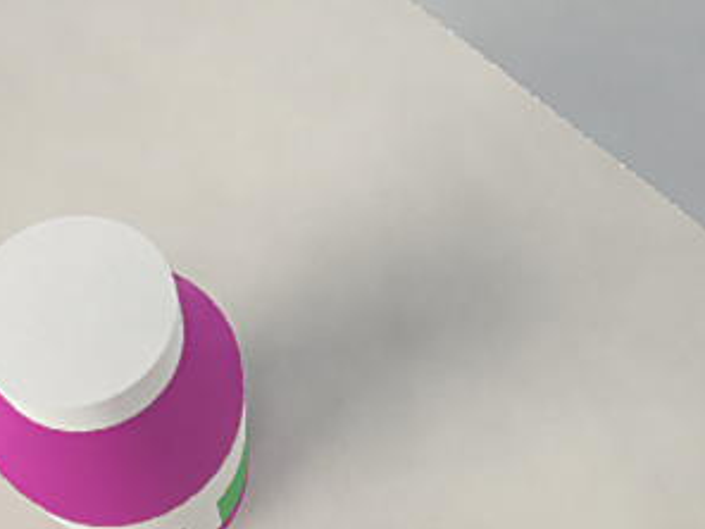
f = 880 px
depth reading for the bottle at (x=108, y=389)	12.2 centimeters
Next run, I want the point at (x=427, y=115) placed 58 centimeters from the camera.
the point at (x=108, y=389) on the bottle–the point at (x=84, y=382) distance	0.4 centimeters
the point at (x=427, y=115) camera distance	29.1 centimeters
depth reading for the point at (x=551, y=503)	24.3 centimeters
